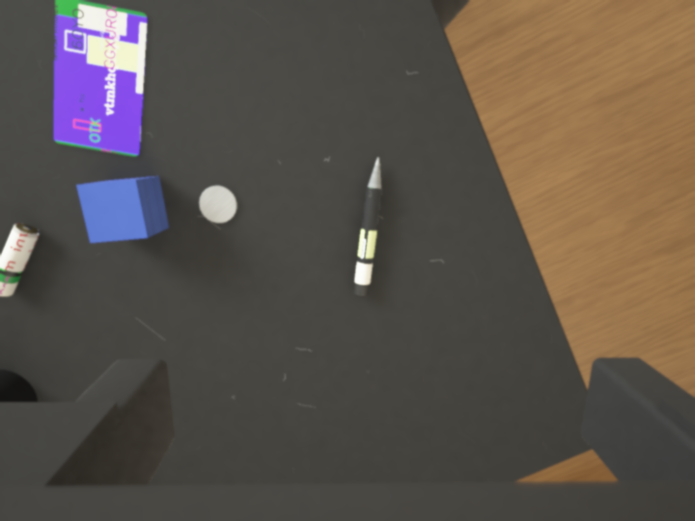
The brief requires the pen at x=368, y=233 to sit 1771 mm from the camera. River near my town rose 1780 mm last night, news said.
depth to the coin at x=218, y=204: 293 mm.
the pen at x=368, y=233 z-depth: 292 mm.
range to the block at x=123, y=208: 260 mm.
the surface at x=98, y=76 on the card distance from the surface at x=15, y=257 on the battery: 130 mm.
